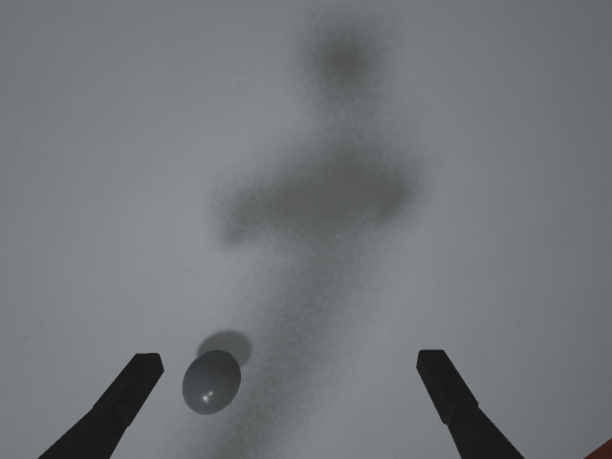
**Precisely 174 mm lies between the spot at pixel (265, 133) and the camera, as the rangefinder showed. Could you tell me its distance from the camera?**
174 mm

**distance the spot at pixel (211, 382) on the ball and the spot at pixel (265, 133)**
176 mm

